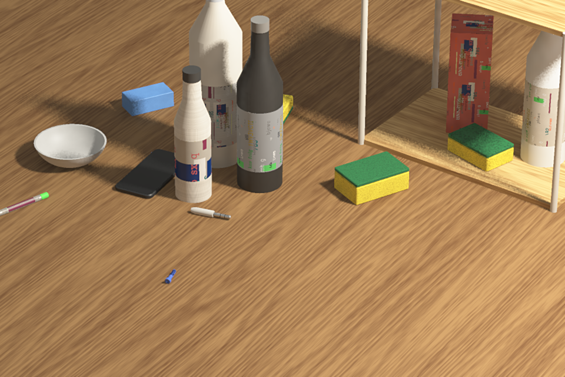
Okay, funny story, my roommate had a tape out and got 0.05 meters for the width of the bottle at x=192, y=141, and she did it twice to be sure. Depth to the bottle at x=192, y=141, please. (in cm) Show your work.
Actual size ~ 5.0 cm (from the question)
Edge pixels: (174, 134), (210, 134)
Size in pixels = 210 - 174 = 36 px
Focal length ~ 2380 px
Depth = focal length * actual size / size in pixels = 2380 * 5.0 / 36 = 330.6 cm
